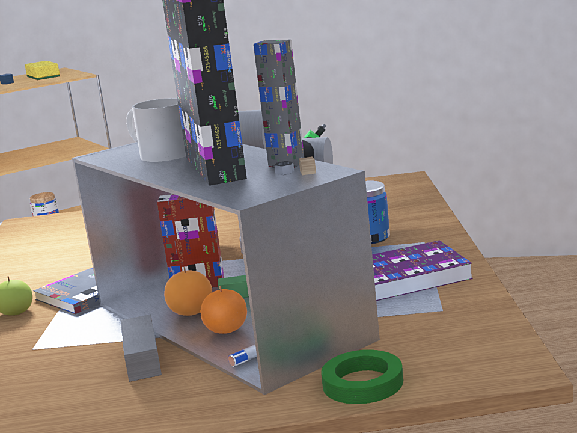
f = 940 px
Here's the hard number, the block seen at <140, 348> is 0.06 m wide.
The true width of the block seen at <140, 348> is 0.06 m.
